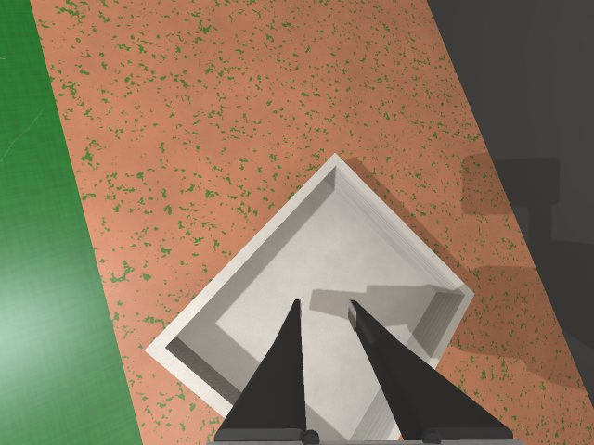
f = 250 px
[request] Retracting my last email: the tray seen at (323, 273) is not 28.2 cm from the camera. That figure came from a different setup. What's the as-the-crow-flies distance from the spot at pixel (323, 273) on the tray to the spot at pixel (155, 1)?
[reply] 26.2 cm
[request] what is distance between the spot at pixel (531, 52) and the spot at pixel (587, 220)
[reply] 29.8 cm
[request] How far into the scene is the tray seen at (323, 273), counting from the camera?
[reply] 20.2 cm
